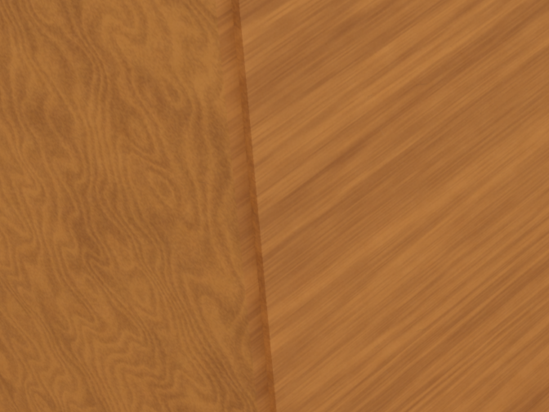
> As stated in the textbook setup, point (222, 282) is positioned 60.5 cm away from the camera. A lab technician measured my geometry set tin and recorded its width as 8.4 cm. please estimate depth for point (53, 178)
Approx. 66.5 cm.
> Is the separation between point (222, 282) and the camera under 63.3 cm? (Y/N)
Y.
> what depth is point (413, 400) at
Approx. 71.7 cm.
